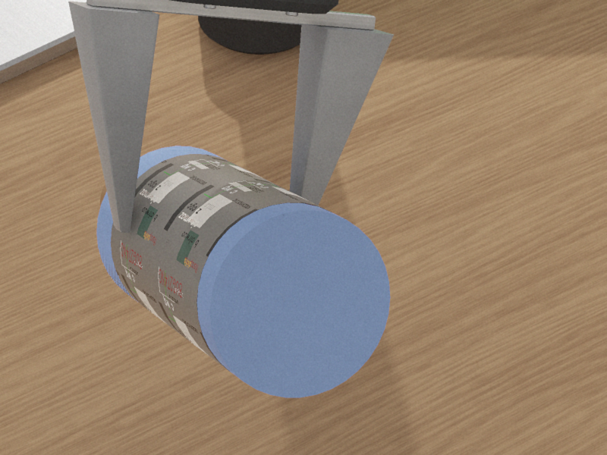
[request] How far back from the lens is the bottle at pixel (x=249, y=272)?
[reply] Roughly 33.1 inches
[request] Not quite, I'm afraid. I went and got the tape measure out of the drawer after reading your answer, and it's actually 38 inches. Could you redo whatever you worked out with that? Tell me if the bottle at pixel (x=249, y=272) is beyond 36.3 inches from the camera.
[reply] Yes
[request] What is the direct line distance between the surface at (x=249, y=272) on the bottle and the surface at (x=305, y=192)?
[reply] Roughly 5.3 inches
